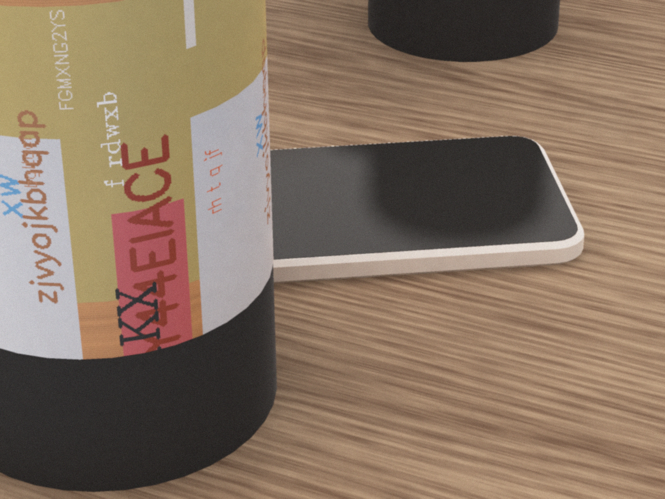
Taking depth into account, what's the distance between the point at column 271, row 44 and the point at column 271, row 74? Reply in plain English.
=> About 28 mm.
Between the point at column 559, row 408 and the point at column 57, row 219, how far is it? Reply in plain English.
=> Looks like 148 mm.
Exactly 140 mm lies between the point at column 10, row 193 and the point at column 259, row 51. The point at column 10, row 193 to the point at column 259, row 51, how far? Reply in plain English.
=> I get 140 mm.
